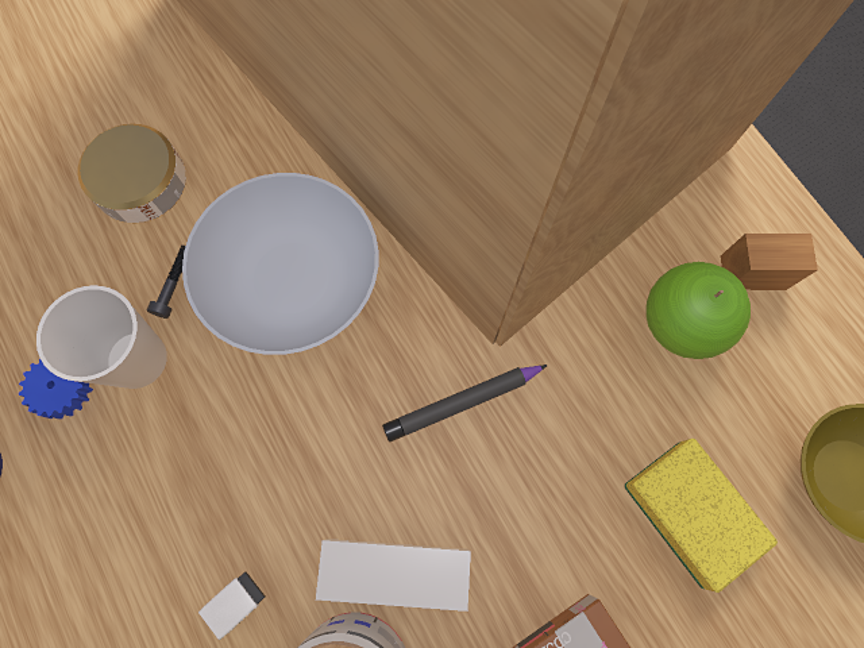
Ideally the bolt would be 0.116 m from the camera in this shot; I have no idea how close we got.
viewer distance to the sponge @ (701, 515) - 0.49 m
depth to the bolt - 0.554 m
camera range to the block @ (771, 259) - 0.529 m
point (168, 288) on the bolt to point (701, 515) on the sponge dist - 0.469 m
